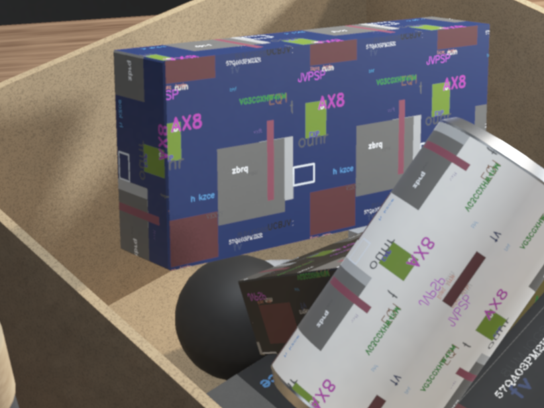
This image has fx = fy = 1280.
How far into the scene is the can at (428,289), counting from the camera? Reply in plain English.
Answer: 45.6 cm, roughly.
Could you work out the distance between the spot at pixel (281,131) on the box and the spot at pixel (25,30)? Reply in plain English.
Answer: 52.4 cm
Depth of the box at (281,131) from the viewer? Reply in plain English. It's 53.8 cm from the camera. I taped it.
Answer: 53.8 cm from the camera.
